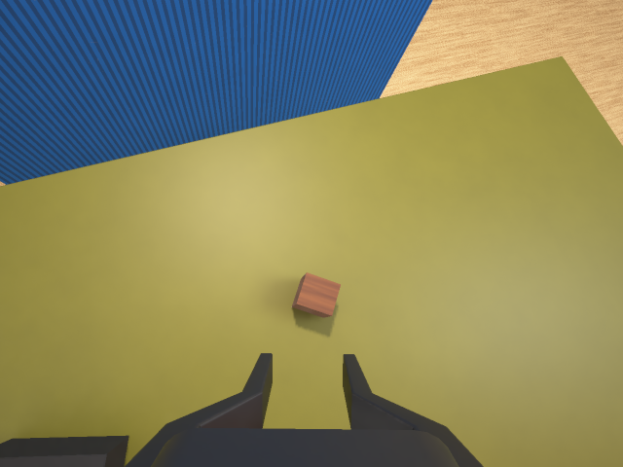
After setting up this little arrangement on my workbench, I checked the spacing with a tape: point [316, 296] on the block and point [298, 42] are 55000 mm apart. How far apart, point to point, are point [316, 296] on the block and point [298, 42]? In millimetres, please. That 55000 mm doesn't fit this picture. I'd estimate 604 mm.
